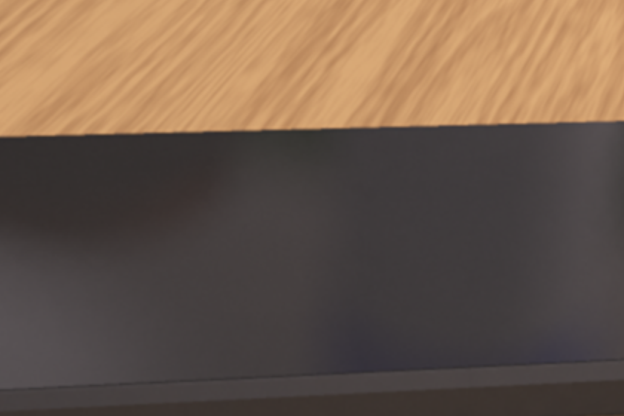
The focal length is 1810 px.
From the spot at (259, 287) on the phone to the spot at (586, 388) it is 4.4 centimetres.
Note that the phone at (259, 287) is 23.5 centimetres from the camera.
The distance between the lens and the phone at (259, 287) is 23.5 centimetres.
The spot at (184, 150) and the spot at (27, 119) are 3.7 centimetres apart.
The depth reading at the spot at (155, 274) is 23.7 centimetres.
